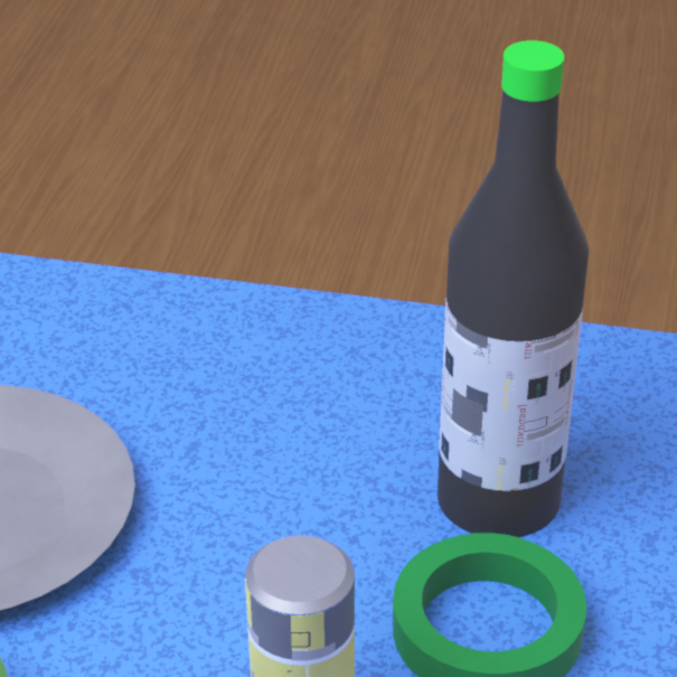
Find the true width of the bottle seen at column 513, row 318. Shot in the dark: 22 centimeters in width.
7.4 centimeters.
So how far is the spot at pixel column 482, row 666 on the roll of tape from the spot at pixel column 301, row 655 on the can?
13.7 centimeters.
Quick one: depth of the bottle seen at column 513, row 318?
93.4 centimeters.
